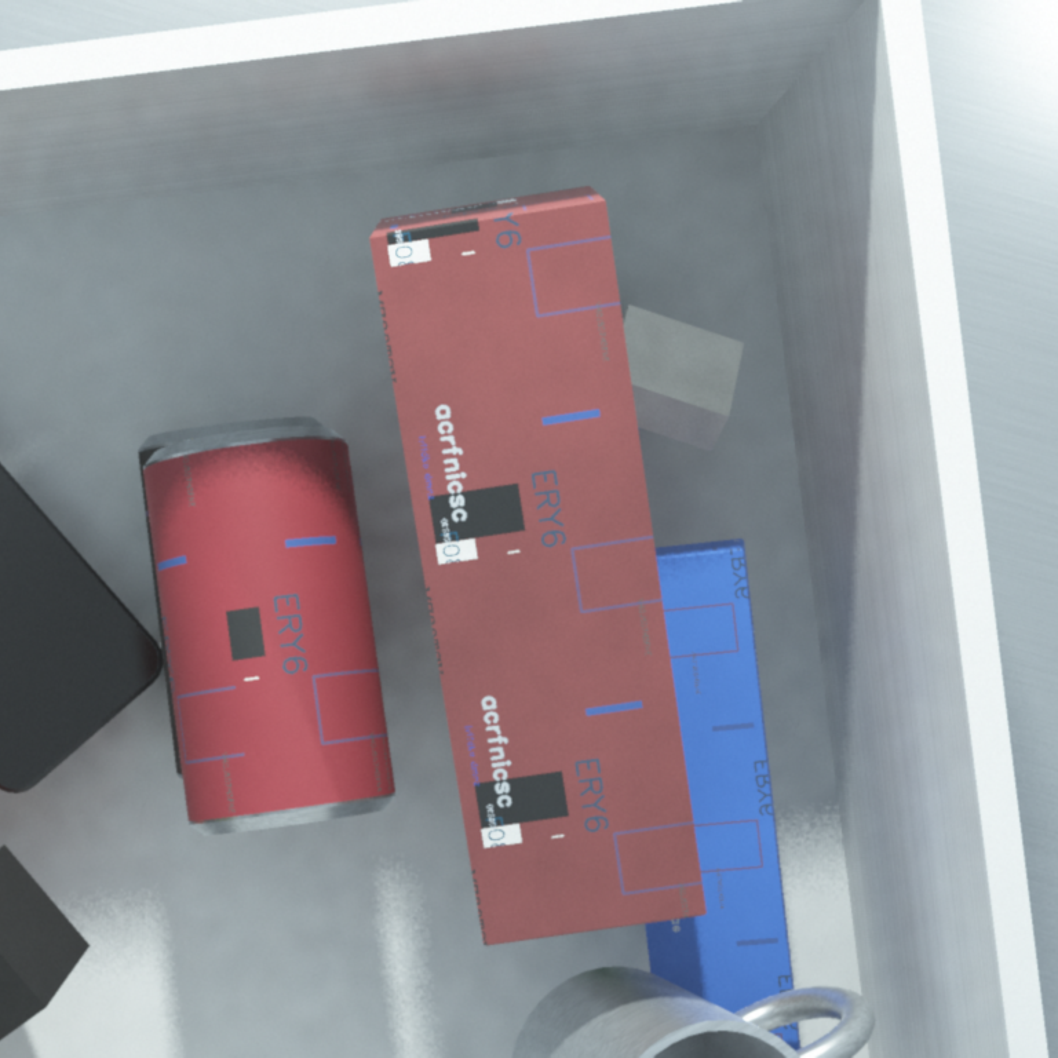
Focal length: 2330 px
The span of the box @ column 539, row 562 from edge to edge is 6.6 centimetres.
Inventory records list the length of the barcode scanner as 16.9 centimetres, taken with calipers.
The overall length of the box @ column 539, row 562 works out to 21.5 centimetres.
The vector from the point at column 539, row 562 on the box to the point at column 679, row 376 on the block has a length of 13.6 centimetres.
